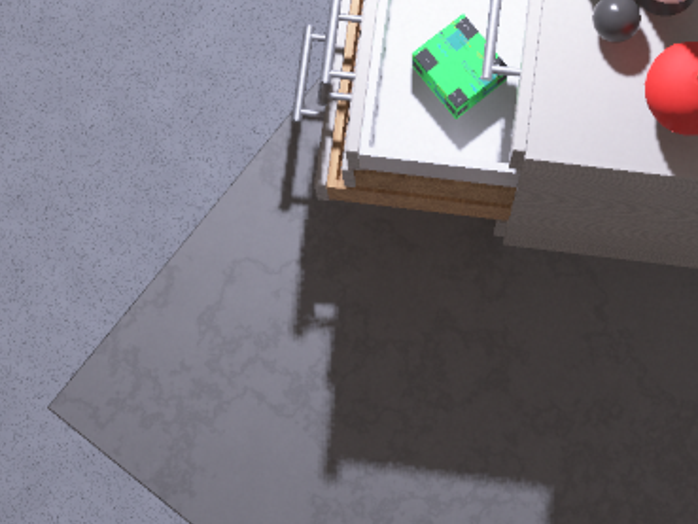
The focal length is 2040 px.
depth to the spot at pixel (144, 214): 3.2 m
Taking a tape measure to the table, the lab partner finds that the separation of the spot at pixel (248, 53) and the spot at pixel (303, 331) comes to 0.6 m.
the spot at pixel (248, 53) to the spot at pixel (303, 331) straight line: 0.6 m
